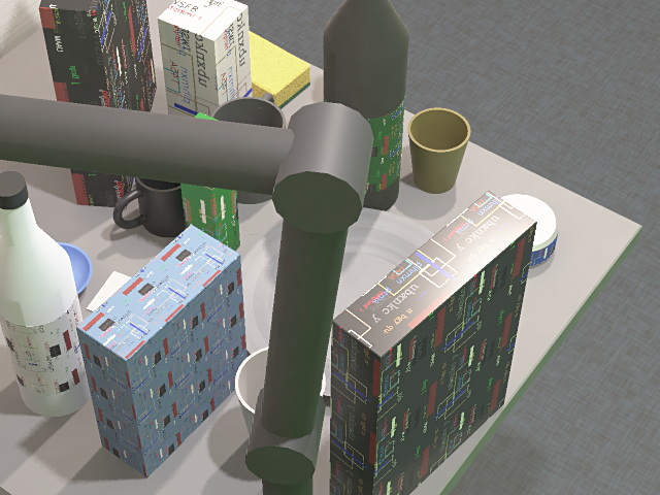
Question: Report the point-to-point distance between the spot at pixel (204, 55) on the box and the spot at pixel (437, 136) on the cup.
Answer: about 28.6 cm

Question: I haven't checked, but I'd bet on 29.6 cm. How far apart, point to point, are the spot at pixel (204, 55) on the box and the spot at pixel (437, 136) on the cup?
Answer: about 28.6 cm

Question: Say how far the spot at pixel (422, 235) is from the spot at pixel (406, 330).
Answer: about 42.4 cm

